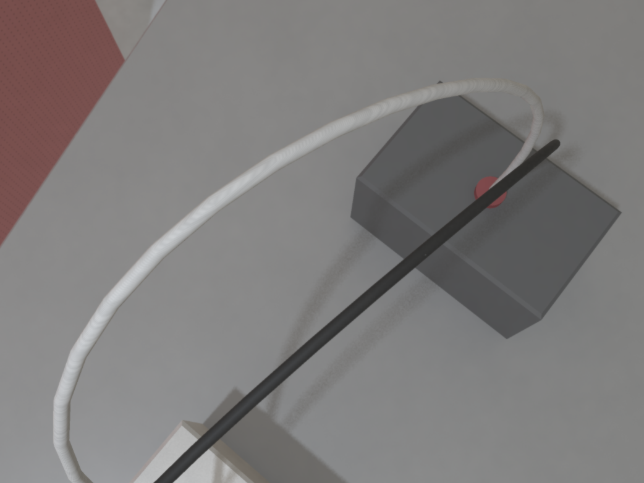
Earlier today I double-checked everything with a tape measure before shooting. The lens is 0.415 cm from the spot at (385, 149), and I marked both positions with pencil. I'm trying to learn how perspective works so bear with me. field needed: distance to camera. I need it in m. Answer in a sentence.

Roughly 0.415 m. The 0.415 cm figure must have the wrong number or unit.

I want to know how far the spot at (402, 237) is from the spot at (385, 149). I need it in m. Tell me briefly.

0.056 m or so.

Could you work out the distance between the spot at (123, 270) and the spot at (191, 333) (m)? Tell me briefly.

Roughly 0.058 m in a straight line.

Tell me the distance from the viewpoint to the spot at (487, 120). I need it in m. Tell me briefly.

0.42 m, roughly.

